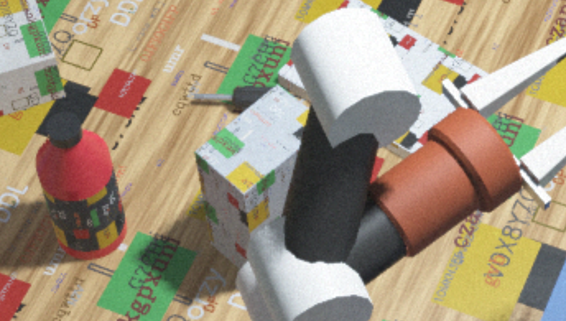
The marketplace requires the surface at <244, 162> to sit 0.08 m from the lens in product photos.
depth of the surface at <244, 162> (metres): 1.7
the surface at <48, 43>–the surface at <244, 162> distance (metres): 0.29
